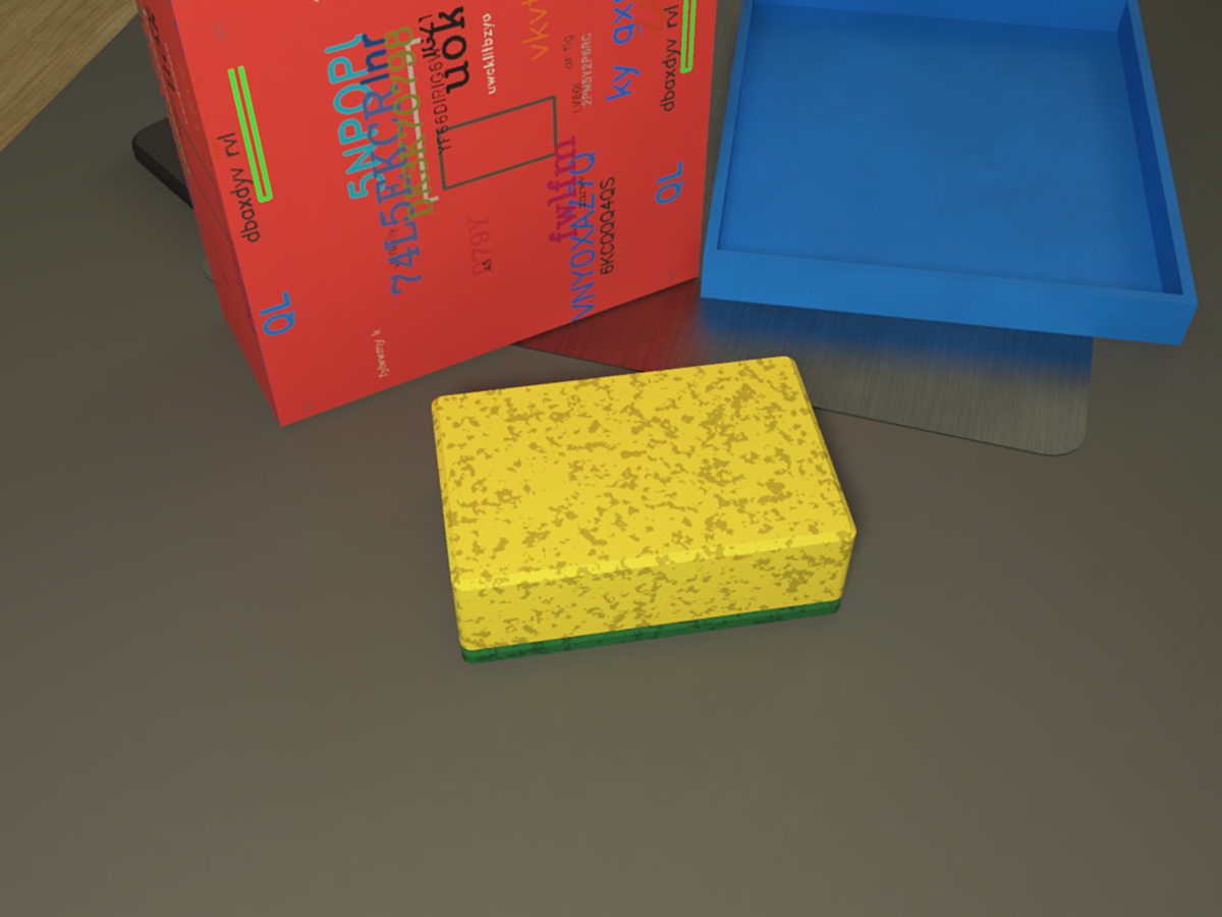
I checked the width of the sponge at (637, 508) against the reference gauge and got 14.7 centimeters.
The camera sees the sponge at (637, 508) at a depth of 51 centimeters.
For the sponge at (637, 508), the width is 14.7 centimeters.
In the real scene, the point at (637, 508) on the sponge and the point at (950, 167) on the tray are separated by 31.9 centimeters, point to point.
